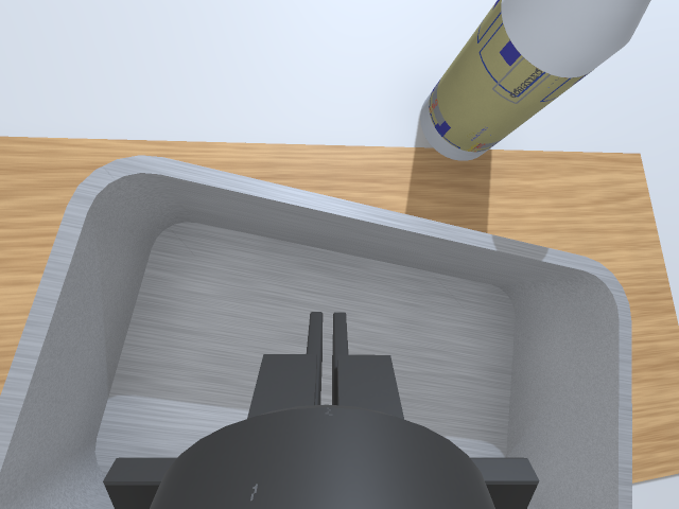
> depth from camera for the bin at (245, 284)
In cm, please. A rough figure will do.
22
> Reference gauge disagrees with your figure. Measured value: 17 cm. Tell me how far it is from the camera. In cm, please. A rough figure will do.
17
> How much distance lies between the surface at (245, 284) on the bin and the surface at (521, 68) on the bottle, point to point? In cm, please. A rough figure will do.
15
